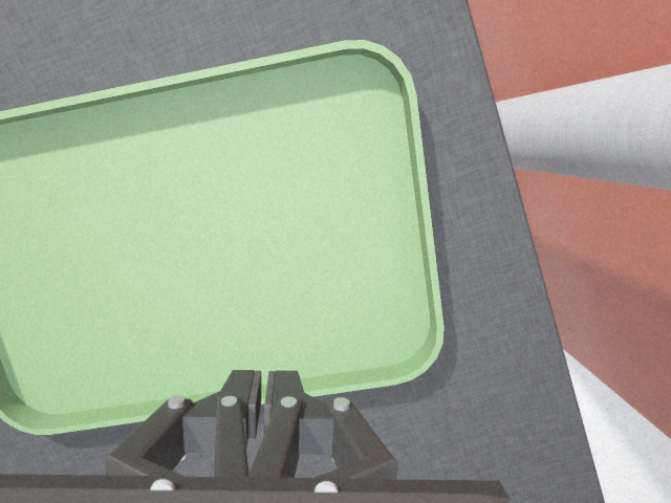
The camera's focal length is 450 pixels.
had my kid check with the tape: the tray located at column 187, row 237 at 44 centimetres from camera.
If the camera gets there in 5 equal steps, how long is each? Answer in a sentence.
It works out to 8.8 centimetres.
